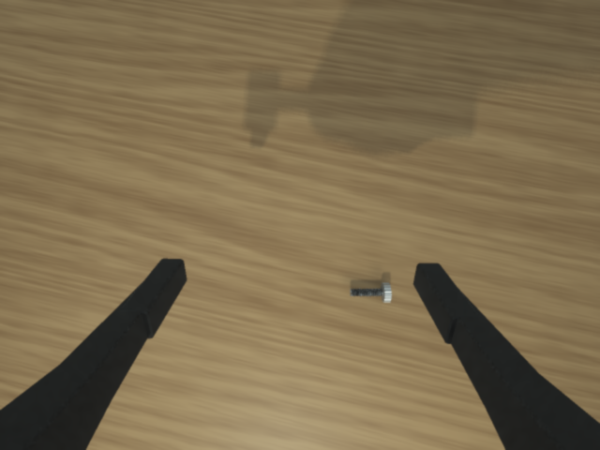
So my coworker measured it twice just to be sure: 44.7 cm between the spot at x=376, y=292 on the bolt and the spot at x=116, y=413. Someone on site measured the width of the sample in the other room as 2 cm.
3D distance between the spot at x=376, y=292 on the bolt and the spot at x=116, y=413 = 44.7 cm
